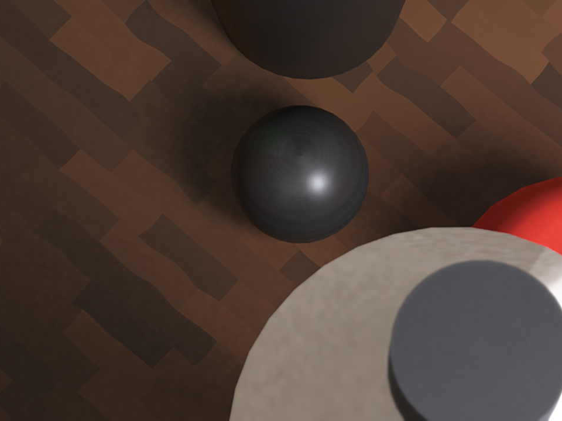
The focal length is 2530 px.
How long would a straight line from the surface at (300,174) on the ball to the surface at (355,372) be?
26.3 centimeters
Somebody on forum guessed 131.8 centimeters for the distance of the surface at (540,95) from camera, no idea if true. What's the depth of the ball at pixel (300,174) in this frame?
70.8 centimeters
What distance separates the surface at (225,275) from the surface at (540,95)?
10.9 centimeters
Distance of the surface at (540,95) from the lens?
75.5 centimeters
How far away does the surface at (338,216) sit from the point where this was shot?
71.6 centimeters
